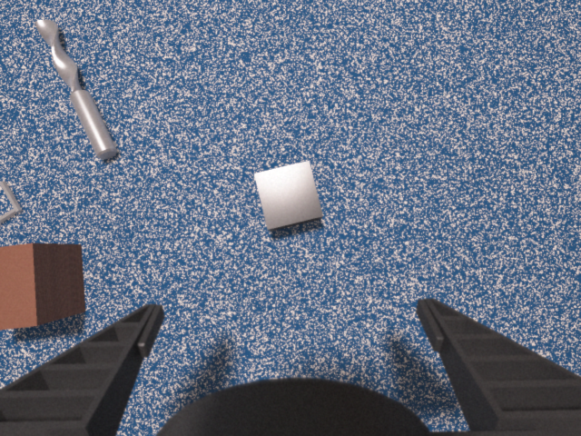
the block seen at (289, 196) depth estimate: 0.215 m
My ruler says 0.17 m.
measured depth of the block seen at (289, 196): 0.17 m
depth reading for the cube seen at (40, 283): 0.154 m
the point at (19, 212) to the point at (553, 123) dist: 0.28 m
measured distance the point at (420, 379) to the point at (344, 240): 0.077 m
